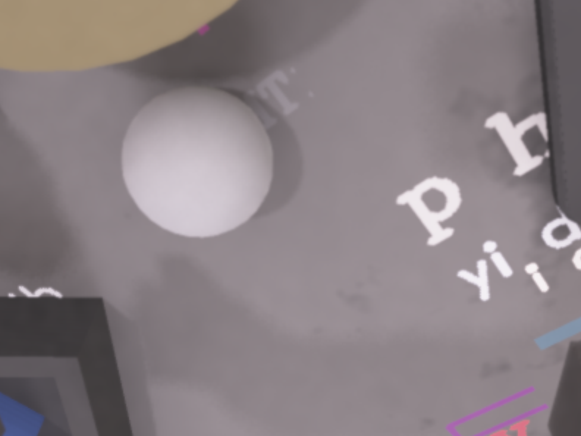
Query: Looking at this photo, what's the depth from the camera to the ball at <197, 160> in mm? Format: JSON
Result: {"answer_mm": 134}
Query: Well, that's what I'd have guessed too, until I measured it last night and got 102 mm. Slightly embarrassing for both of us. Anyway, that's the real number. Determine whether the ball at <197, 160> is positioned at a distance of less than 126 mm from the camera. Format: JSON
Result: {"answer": true}
